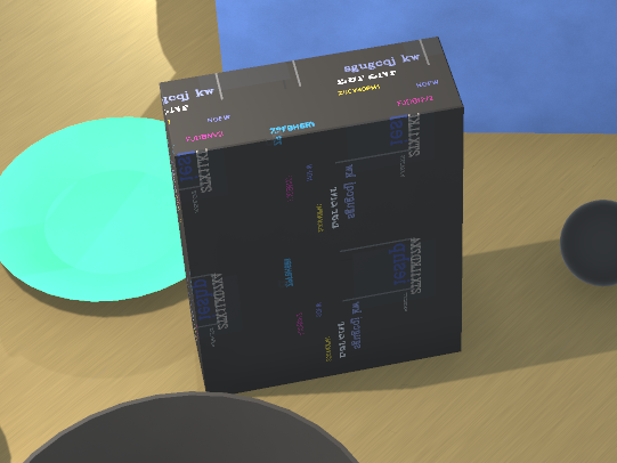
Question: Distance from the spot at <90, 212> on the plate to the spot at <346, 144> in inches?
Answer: approx 12 inches

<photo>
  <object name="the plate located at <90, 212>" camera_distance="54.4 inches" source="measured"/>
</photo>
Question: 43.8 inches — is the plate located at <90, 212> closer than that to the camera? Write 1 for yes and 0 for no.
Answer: 0

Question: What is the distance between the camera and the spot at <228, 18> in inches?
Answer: The camera is 53.4 inches from the spot at <228, 18>.

